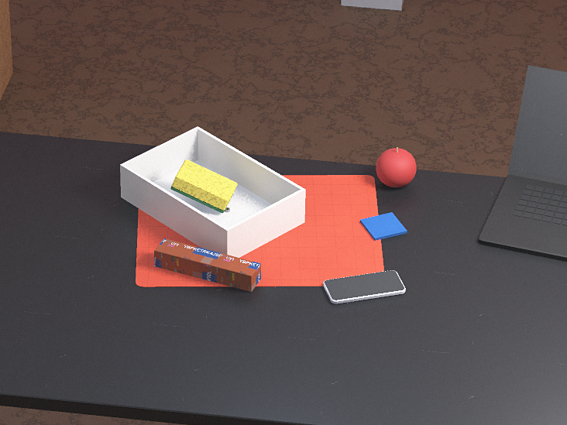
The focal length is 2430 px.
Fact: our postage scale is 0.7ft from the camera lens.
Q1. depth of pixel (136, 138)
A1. 21ft.

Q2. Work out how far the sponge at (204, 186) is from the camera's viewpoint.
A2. 15ft.

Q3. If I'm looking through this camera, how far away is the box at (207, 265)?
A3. 15ft.

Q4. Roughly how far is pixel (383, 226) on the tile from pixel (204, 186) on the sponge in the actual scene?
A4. 1ft.

